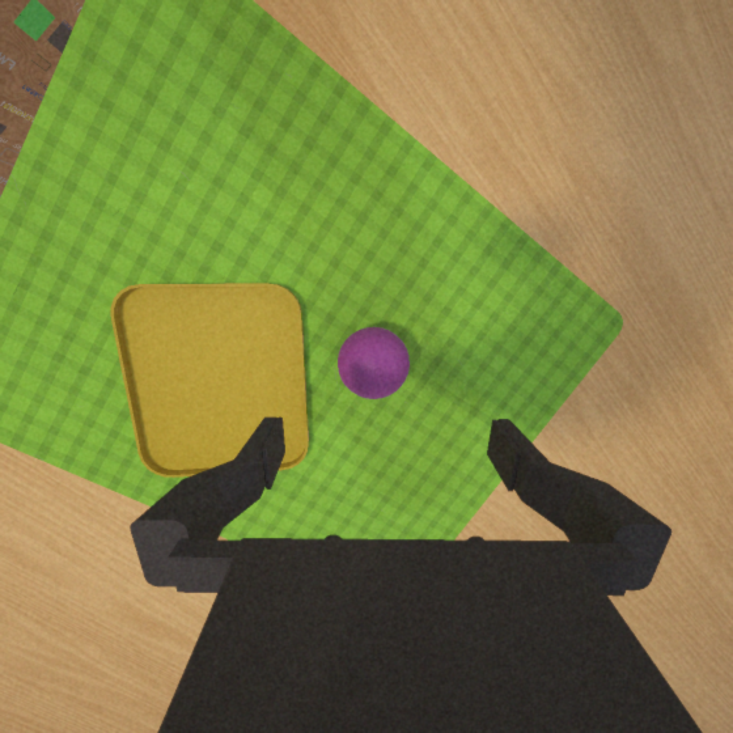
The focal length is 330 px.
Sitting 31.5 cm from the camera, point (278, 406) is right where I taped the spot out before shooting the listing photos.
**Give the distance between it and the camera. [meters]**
0.315

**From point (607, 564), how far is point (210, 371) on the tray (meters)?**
0.3

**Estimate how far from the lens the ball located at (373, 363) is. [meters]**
0.254

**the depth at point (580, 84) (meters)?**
0.279

